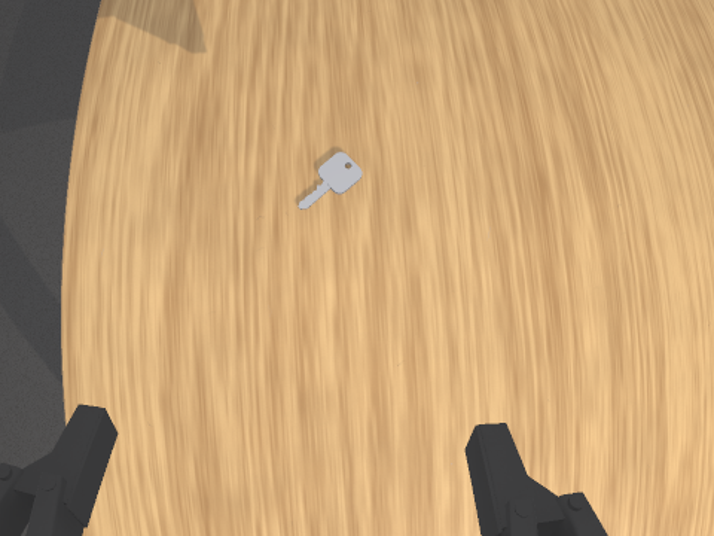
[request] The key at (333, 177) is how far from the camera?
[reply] around 26 cm
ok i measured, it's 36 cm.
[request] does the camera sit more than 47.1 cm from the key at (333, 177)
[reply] no
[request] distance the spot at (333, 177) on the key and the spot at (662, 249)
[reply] around 31.1 cm
